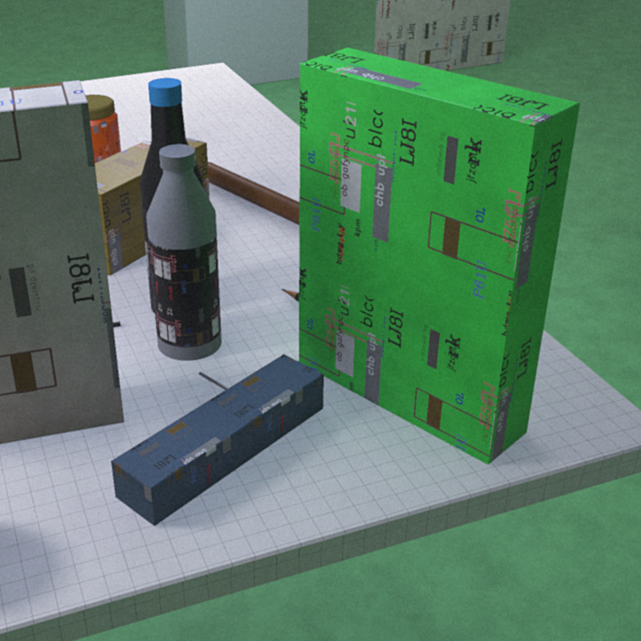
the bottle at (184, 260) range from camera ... 81 cm
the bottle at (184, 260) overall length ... 20 cm
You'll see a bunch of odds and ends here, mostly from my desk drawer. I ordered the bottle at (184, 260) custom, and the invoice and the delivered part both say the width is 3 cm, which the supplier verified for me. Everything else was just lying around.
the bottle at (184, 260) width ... 3 cm
